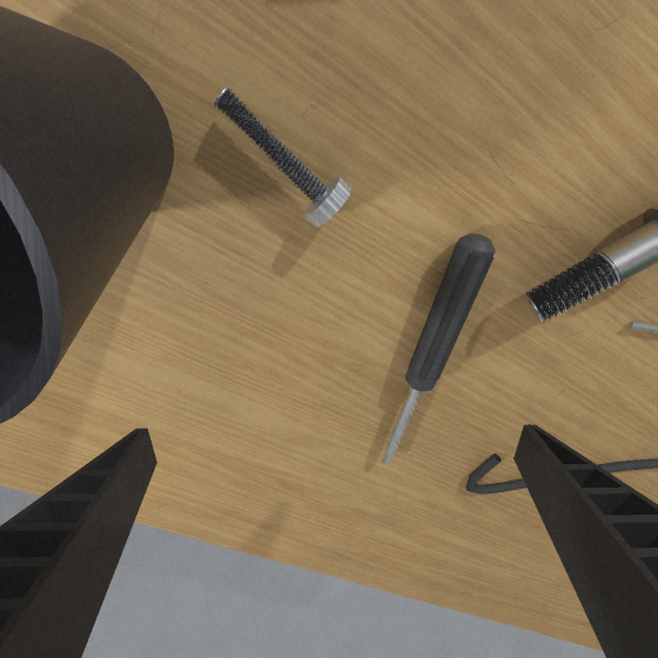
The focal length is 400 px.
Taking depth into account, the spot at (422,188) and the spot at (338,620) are 114.3 inches apart.
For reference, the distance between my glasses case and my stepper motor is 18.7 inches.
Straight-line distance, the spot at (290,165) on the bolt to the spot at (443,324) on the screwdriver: 3.6 inches.
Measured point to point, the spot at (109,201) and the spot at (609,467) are 11.7 inches apart.
